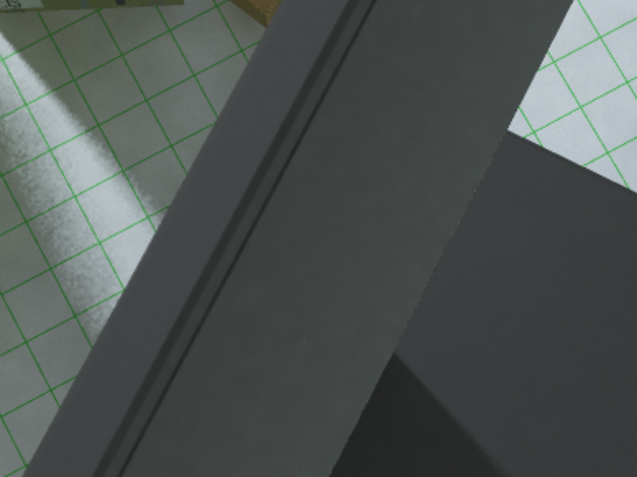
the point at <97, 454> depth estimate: 23 cm
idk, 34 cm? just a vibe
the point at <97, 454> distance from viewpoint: 23 cm
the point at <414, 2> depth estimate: 28 cm
